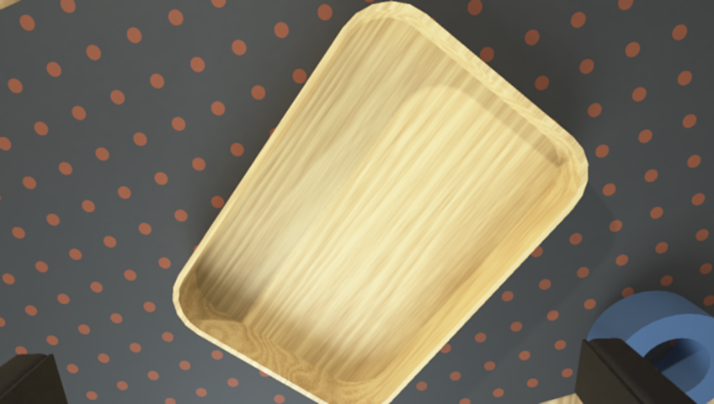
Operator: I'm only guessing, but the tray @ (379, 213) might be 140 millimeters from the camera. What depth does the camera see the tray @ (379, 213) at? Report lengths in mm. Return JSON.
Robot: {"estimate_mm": 168}
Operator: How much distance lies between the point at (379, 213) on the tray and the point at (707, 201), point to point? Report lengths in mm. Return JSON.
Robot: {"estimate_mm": 143}
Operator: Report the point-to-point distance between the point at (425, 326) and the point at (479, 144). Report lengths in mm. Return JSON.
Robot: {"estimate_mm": 88}
